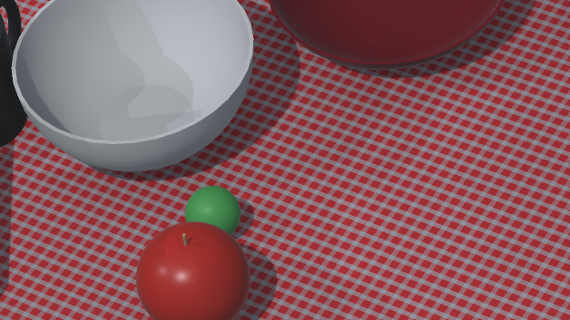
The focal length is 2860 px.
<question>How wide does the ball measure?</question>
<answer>0.04m</answer>
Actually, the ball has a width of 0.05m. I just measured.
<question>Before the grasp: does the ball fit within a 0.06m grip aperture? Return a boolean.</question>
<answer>True</answer>
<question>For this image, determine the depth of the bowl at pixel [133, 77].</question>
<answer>2.84m</answer>
